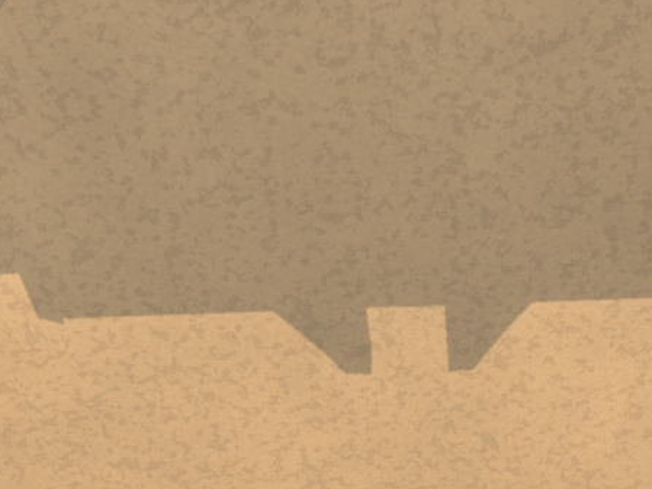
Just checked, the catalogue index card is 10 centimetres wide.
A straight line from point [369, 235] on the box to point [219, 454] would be 4.8 centimetres long.
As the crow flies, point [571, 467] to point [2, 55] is 11 centimetres.
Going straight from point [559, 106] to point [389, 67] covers 2.4 centimetres.
